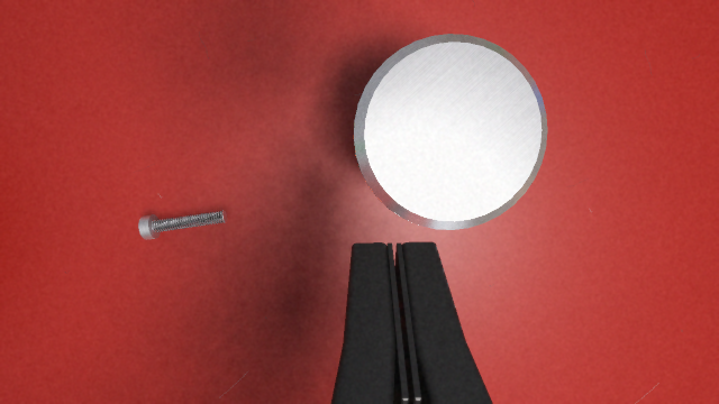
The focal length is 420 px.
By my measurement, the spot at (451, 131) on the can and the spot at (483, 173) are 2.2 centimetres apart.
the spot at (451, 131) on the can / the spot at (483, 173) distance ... 2.2 centimetres.
